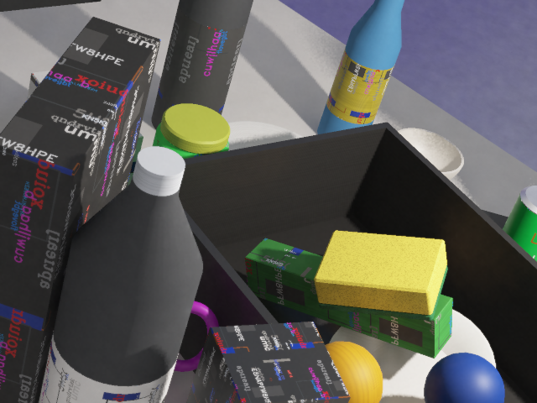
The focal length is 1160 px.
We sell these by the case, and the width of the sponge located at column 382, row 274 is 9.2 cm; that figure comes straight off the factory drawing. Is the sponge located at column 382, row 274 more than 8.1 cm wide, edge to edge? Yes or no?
Yes.
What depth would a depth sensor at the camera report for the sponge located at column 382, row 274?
125.9 cm.
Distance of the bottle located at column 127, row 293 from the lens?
93 cm.
